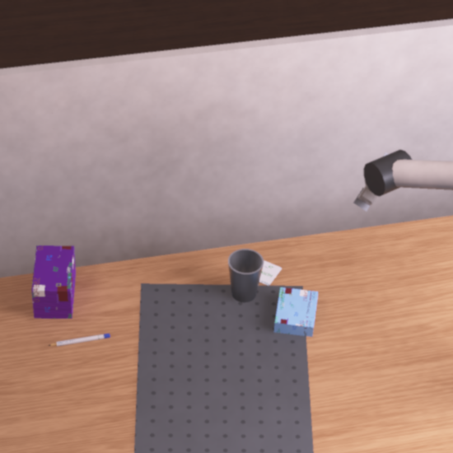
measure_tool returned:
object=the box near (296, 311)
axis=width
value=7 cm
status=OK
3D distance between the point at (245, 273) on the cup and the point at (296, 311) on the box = 12 cm
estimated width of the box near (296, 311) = 7 cm
